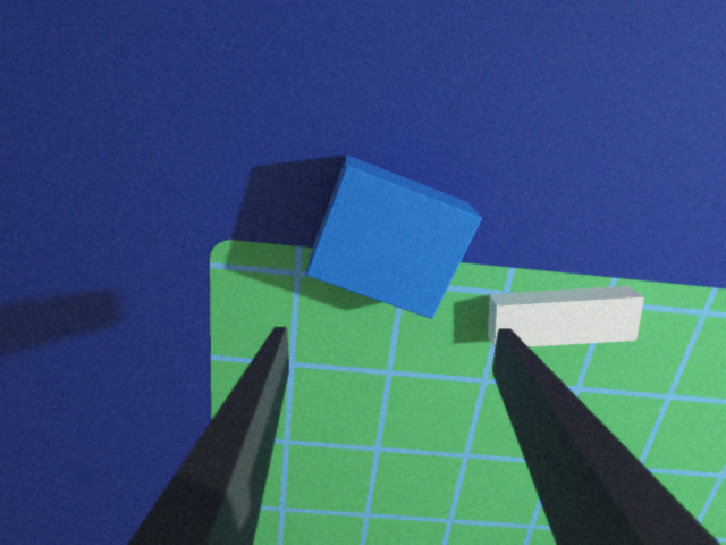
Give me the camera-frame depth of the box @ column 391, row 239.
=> It's about 206 millimetres away.
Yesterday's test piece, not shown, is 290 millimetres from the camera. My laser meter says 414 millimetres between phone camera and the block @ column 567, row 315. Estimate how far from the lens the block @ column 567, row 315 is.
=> The camera is 414 millimetres from the block @ column 567, row 315.
